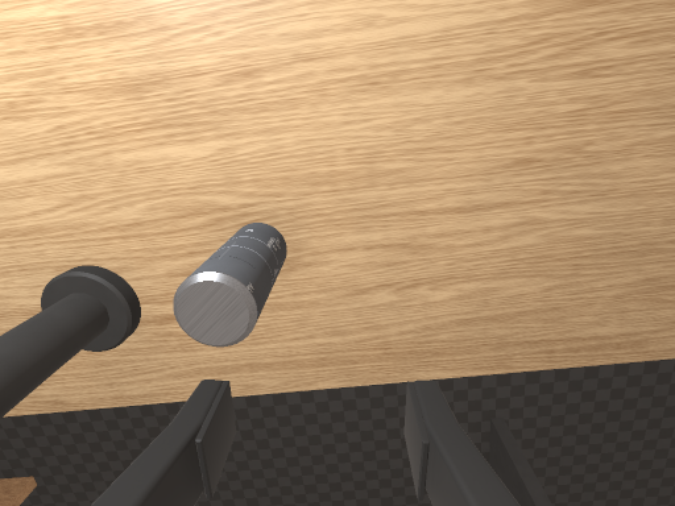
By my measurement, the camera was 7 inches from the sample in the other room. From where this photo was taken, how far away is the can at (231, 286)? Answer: 8.4 inches
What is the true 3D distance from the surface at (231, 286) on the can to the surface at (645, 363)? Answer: 69.4 inches
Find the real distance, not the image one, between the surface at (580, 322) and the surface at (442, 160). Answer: 9 inches
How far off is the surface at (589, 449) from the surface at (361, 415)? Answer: 39.3 inches
